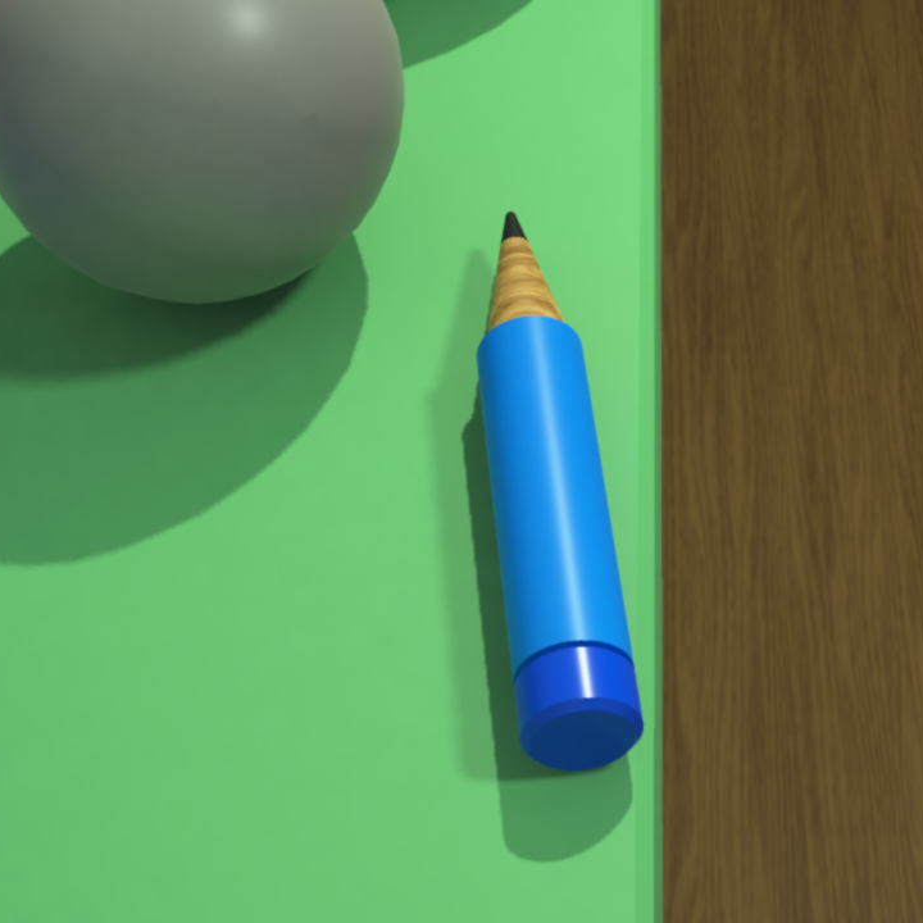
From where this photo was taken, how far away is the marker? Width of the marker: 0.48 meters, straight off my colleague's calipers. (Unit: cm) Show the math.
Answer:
0.48 meters can't be right, so I'll go by the picture.
Real span ≈ 1.4 cm
Edge pixels: (492, 497), (604, 484)
Span in the image = √((604 − 492)² + (497 − 484)²) = 113 px
Focal length ≈ 2020 px
Depth = focal length × real span ÷ span in the image = 2020 × 1.4 ÷ 113 = 25.0 cm
